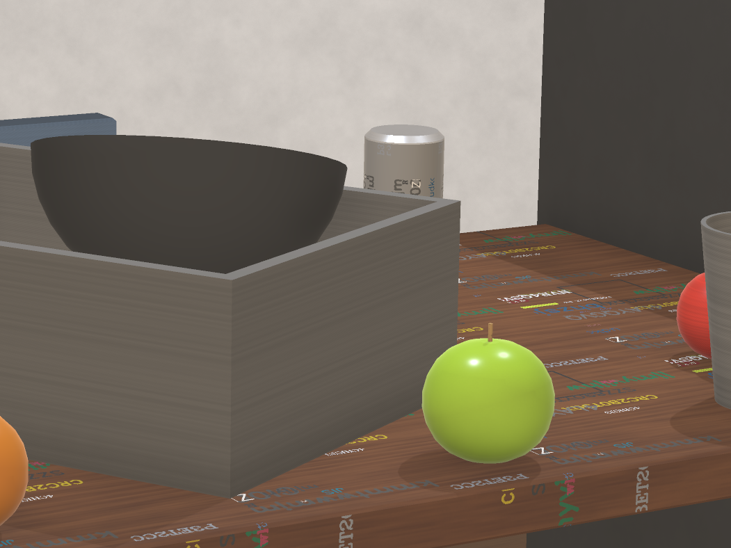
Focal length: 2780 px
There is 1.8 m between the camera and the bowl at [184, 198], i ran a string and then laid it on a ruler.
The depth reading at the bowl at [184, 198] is 1.8 m.
